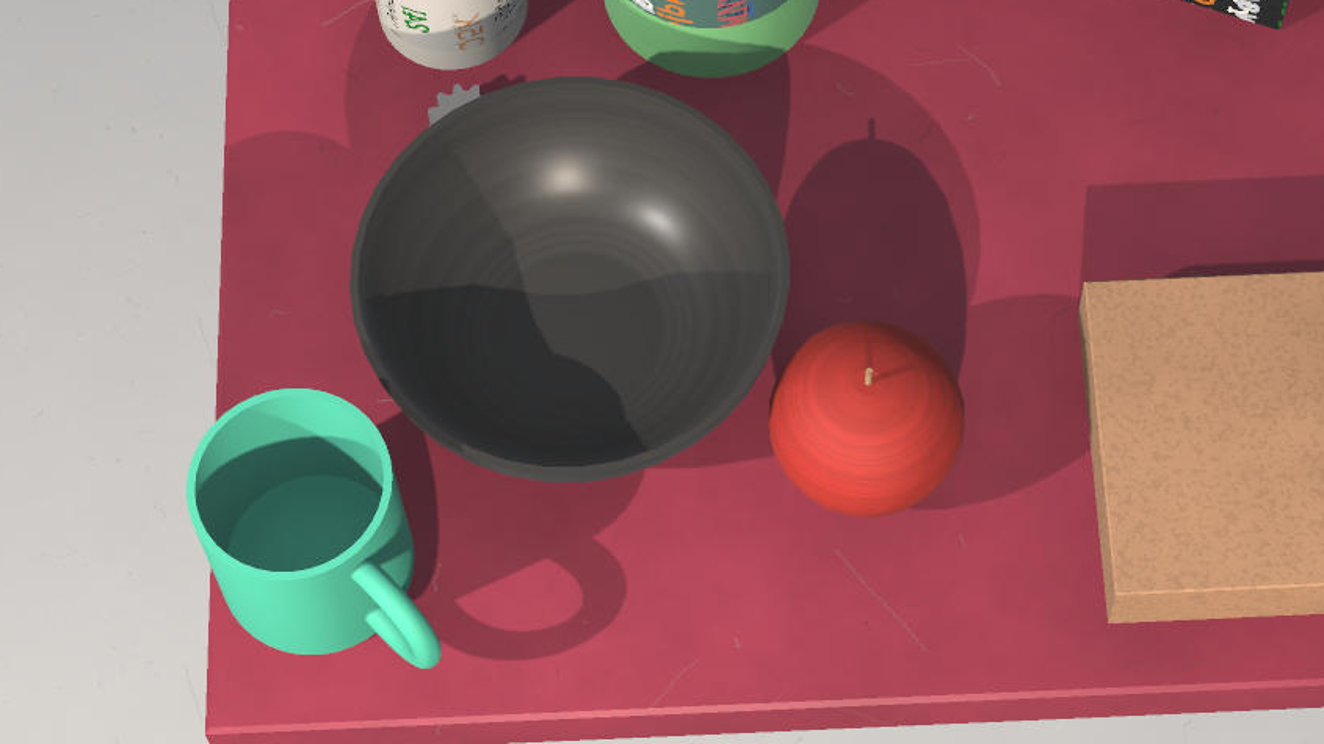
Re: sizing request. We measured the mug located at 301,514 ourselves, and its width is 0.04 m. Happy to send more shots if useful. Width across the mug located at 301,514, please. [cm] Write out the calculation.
Physical size = 4.0 cm (your figure)
No estimate is needed, so the answer is 4.0 cm.
